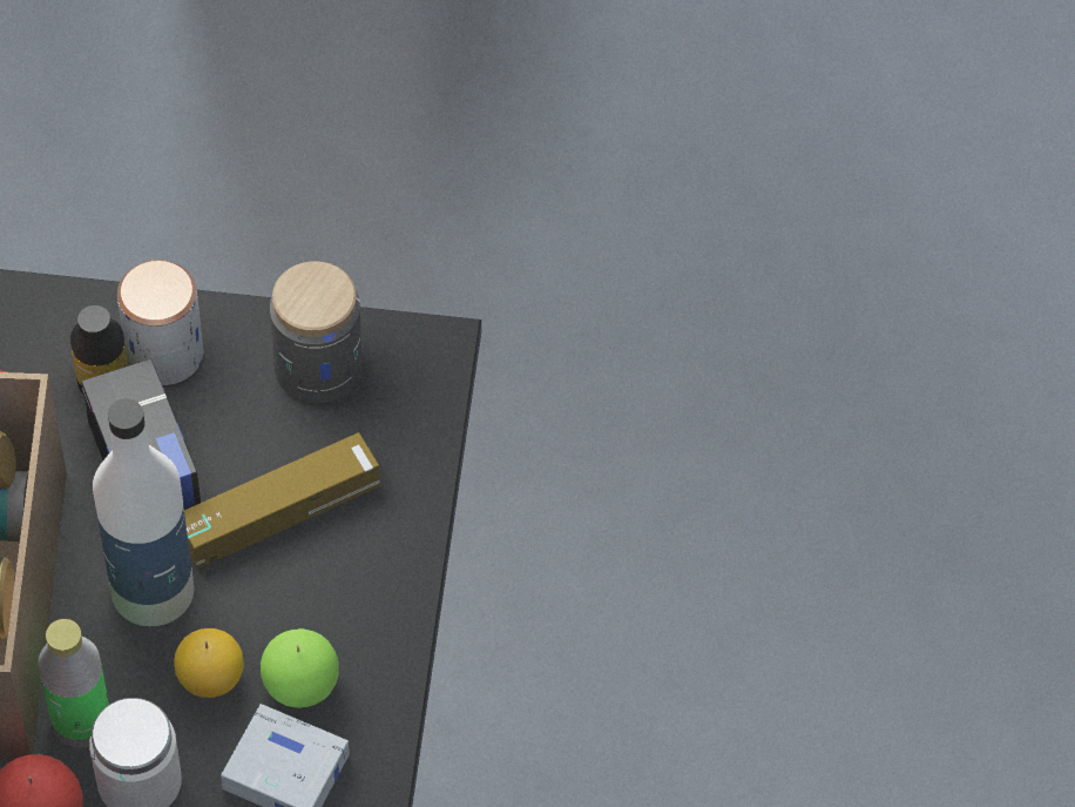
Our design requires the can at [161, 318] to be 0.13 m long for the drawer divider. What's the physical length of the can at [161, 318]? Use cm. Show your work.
Distance: about 305.0 cm
Edge pixels: (152, 261), (168, 385)
Size in pixels = sqrt((168 - 152)^2 + (385 - 261)^2) = 125 px
Focal length: about 3250 px
True size = distance * size in pixels / focal length = 305.0 * 125 / 3250 = 11.7 cm
